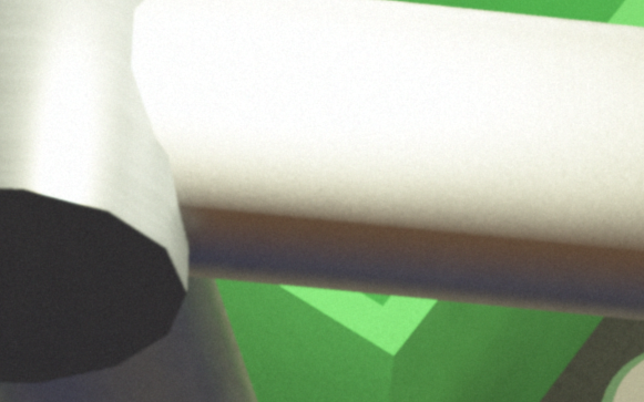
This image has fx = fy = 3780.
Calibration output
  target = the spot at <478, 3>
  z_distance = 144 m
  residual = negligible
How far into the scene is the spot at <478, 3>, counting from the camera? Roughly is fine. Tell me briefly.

That 144 m doesn't fit this picture. I'd estimate 144 centimetres.

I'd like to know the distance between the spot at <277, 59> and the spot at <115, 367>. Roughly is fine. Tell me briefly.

About 10 centimetres, straight-line.

